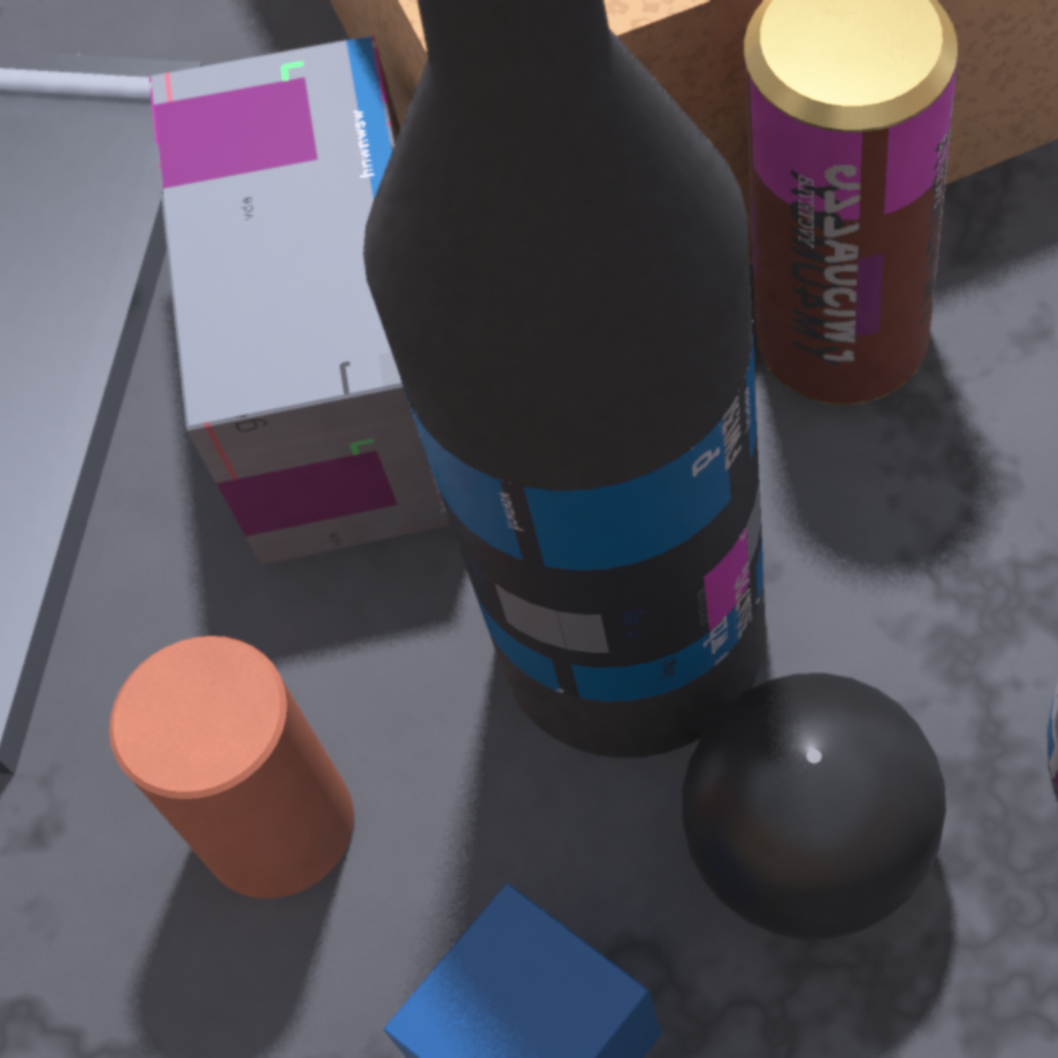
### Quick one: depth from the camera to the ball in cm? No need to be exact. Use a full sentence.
The camera is separated from the ball by 45 cm.

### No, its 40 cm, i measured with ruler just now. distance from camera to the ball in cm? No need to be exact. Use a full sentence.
The scene depth at the ball is 40 cm.

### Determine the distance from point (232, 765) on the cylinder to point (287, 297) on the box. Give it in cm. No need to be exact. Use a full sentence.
From point (232, 765) on the cylinder to point (287, 297) on the box it is 12 cm.

